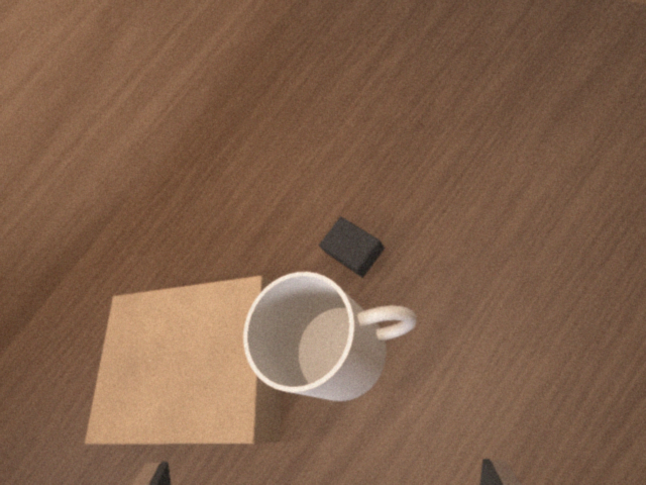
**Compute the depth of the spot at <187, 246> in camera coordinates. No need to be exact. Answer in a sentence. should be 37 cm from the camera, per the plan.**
That's 50 cm.

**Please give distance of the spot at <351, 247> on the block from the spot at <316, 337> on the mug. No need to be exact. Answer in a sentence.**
I'd say 9 cm.

